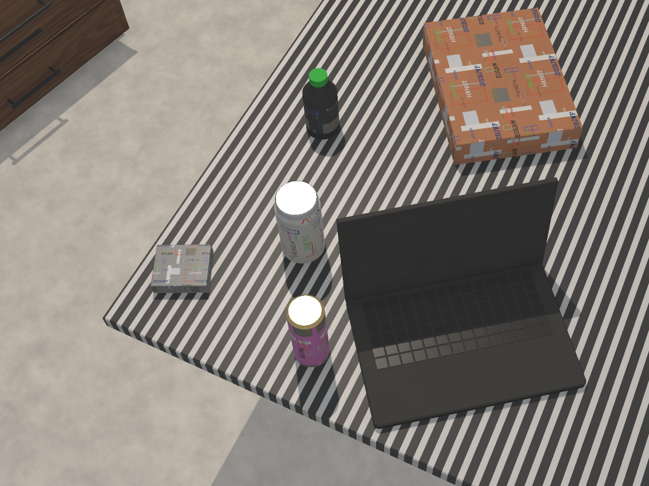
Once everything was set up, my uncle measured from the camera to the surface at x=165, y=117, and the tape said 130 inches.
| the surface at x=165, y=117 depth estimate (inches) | 130 |
